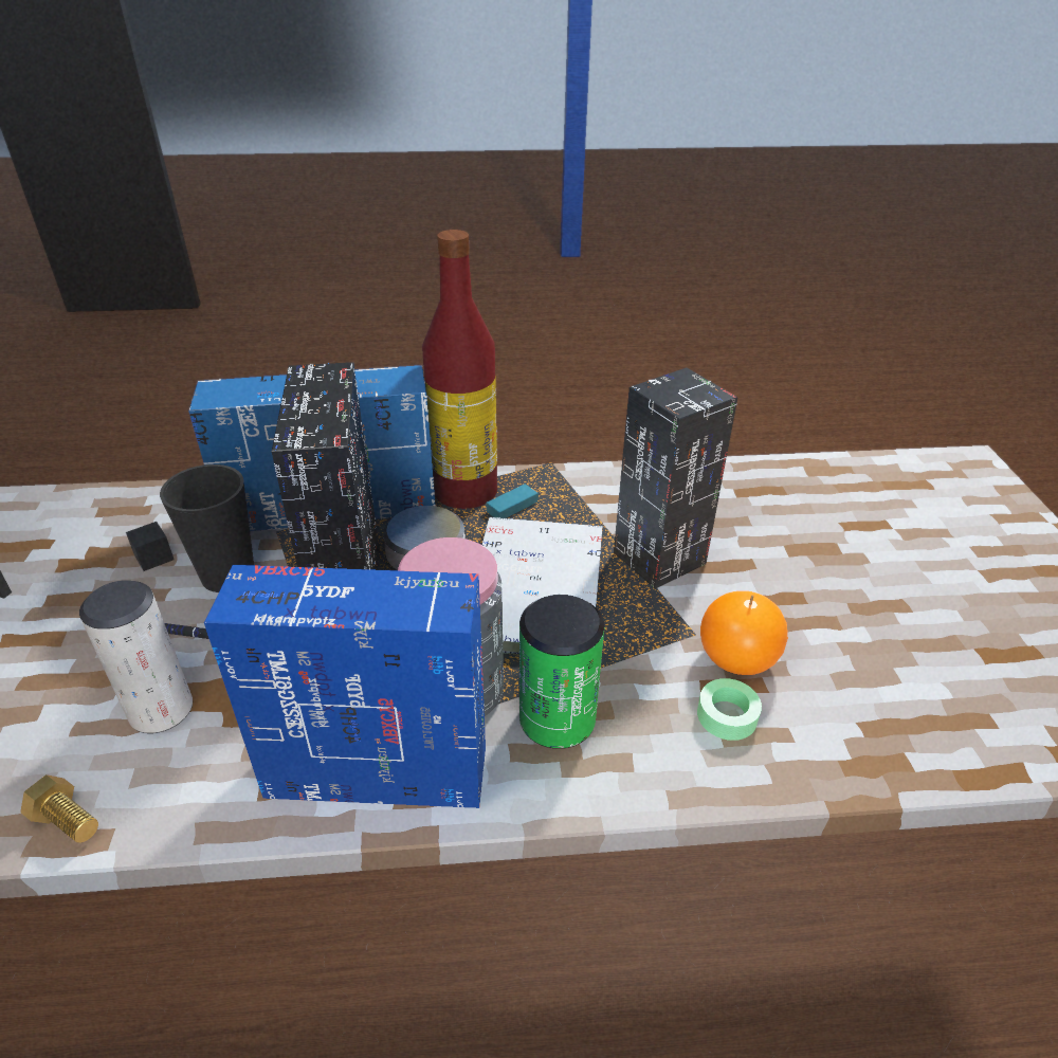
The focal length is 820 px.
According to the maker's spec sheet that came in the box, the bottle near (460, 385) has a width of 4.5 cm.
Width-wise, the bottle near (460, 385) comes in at 4.5 cm.
